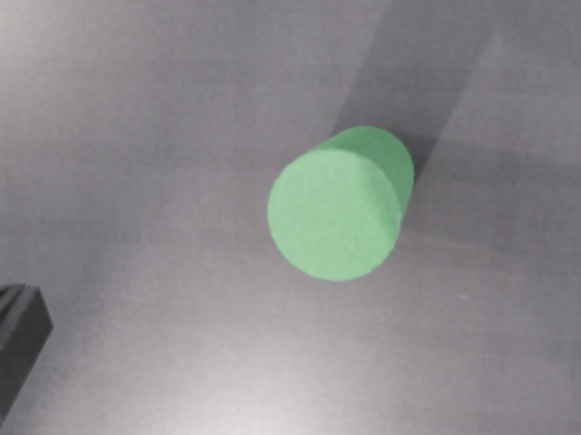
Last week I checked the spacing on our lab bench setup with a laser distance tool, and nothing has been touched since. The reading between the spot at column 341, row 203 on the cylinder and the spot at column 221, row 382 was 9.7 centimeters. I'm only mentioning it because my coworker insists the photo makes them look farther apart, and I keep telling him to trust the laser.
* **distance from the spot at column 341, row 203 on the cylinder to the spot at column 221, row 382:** 9.7 centimeters
